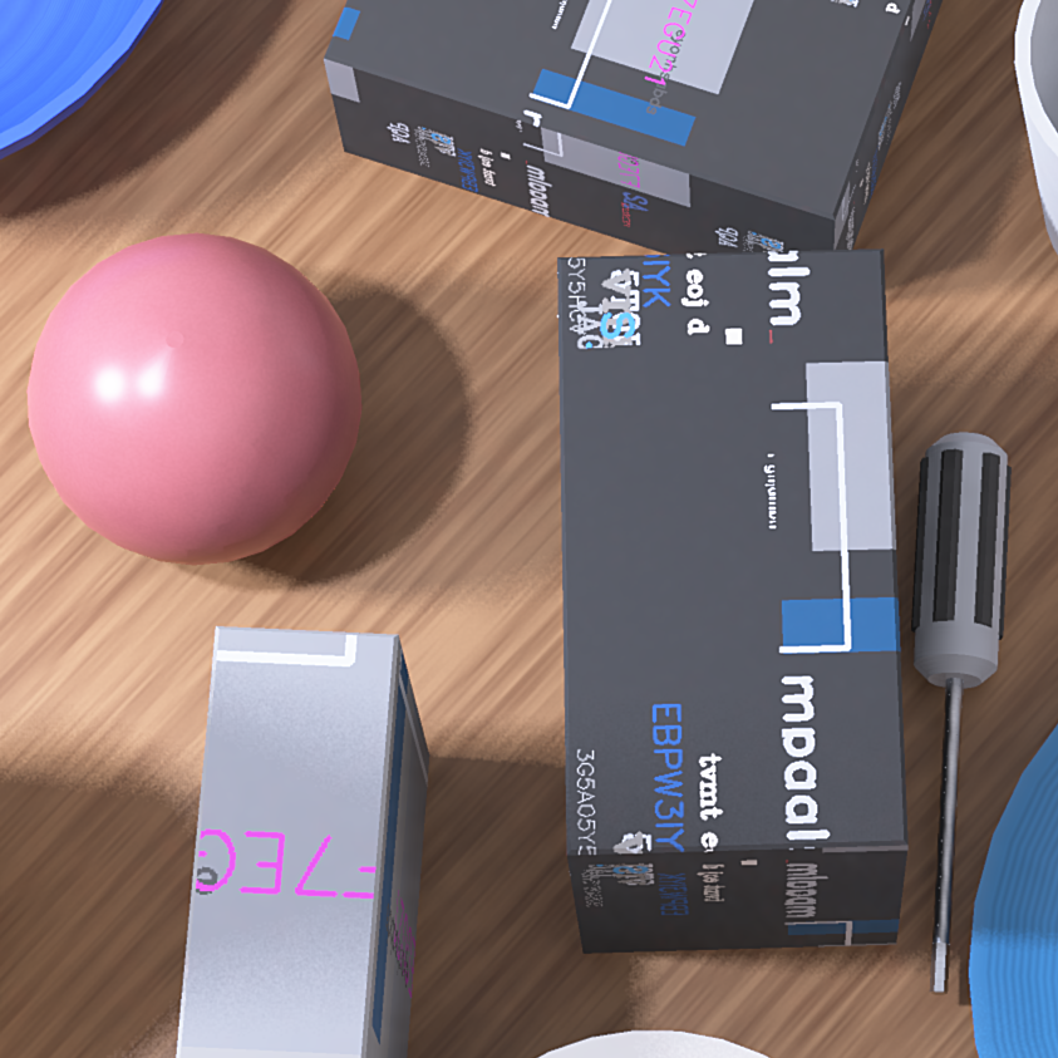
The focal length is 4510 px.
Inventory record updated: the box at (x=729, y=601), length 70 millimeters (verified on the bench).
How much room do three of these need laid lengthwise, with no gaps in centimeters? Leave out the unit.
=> 21
